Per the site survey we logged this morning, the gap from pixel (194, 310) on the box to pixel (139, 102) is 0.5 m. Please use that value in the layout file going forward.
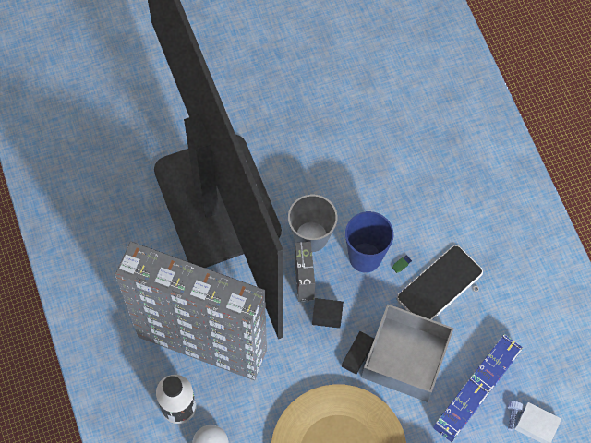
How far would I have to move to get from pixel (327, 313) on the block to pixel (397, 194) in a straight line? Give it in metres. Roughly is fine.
0.2 m
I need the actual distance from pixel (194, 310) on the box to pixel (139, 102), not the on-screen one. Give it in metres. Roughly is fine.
0.5 m
